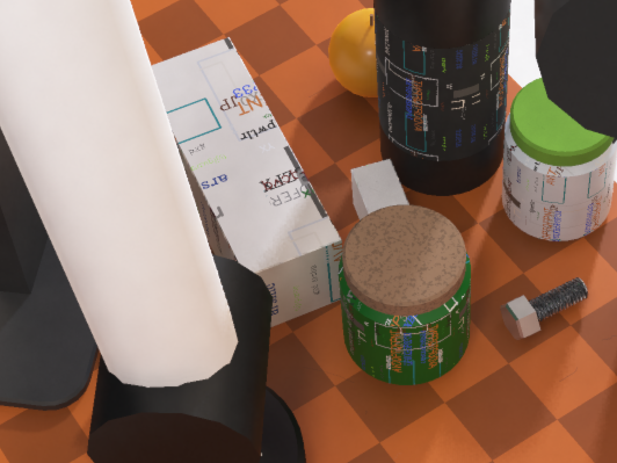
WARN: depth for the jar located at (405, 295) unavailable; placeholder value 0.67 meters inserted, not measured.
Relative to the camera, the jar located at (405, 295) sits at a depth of 1.07 meters.
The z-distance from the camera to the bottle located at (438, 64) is 1.117 meters.
